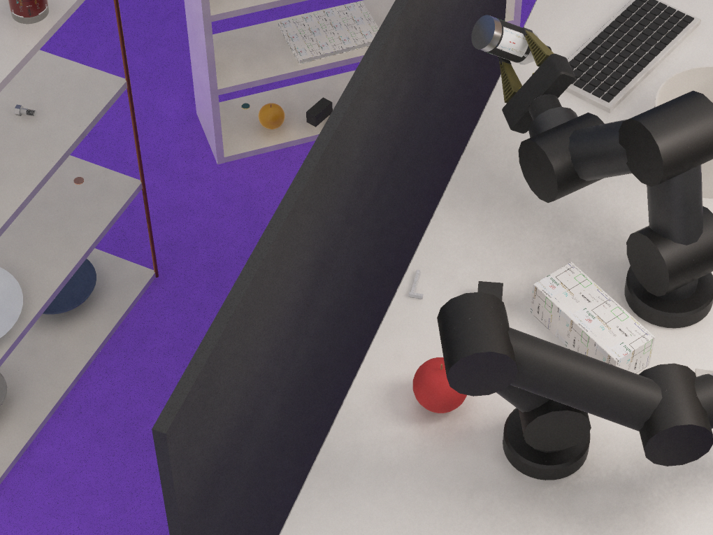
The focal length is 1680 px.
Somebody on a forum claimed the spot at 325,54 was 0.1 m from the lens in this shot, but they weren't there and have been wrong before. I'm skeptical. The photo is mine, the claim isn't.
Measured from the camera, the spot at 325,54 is 3.91 m away.
